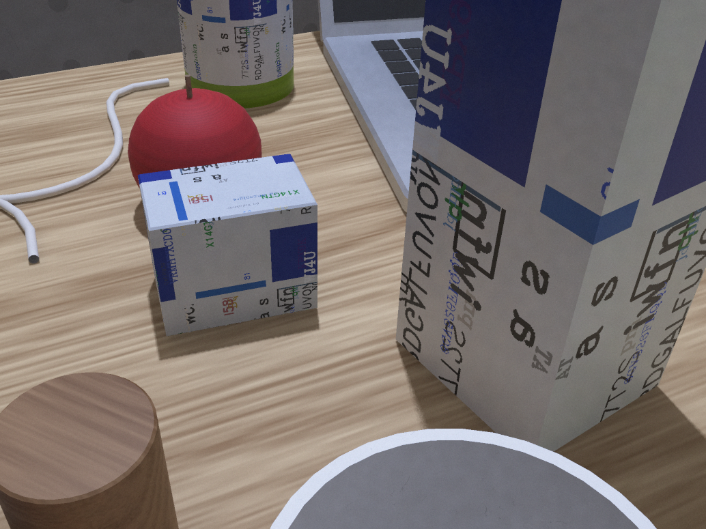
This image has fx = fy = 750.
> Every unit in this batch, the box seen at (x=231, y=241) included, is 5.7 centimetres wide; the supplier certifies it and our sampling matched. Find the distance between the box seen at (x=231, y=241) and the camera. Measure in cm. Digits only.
25.5
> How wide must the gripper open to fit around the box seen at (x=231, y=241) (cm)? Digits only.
5.7
